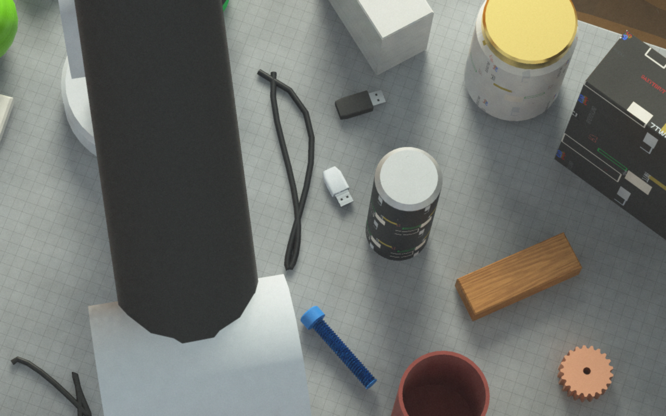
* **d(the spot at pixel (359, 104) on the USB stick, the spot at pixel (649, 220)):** 262 mm.
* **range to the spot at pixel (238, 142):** 1190 mm.
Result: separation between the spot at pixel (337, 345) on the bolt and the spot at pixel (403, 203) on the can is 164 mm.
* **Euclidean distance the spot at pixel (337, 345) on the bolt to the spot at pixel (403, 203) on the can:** 164 mm.
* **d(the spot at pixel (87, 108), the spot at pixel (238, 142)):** 665 mm.
